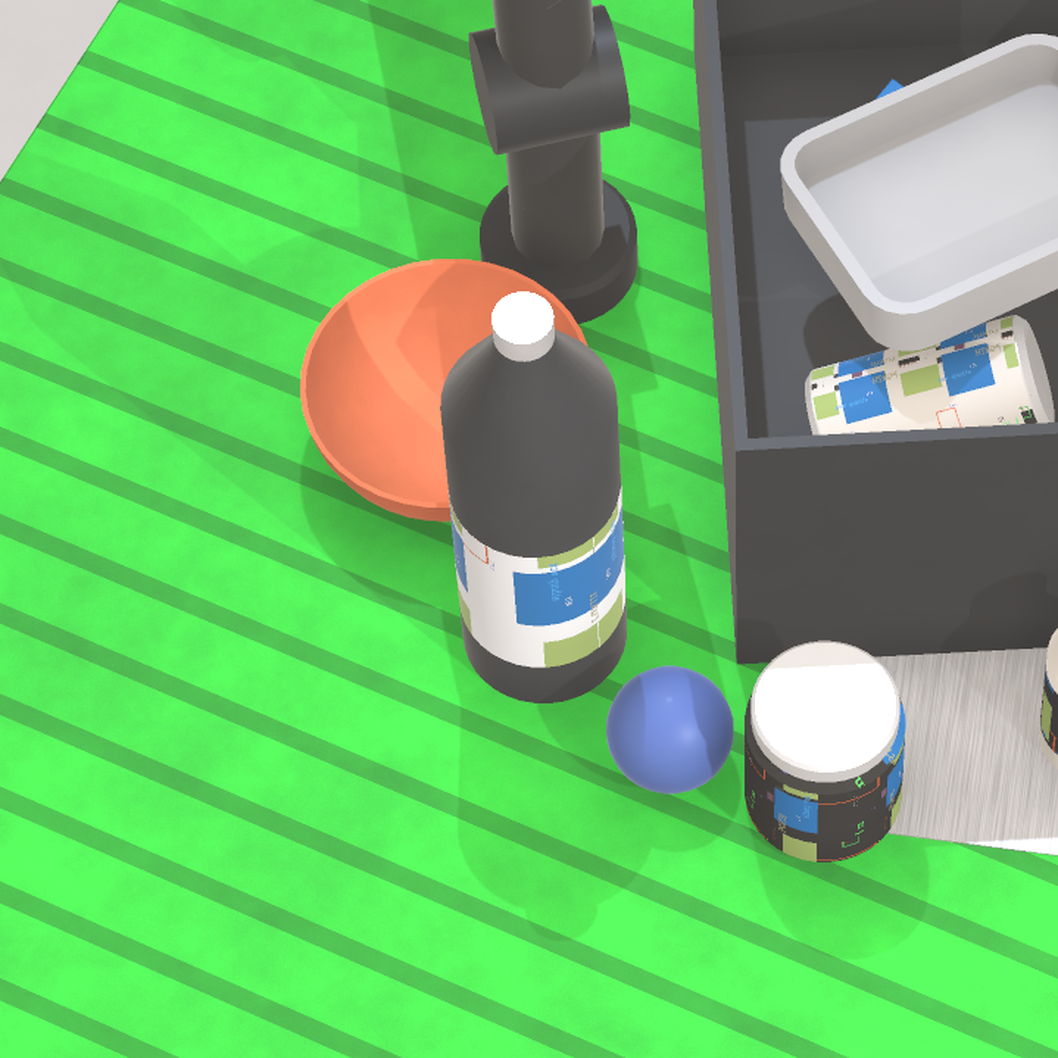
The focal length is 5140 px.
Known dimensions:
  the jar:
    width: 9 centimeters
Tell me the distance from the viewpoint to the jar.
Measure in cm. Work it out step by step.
Physical size ≈ 9.0 cm (your figure)
Edges: (745, 751), (904, 751)
Apparent size = 904 - 745 = 159 px
Distance = focal length × physical size / apparent size = 5140 × 9.0 / 159 = 290.9 cm
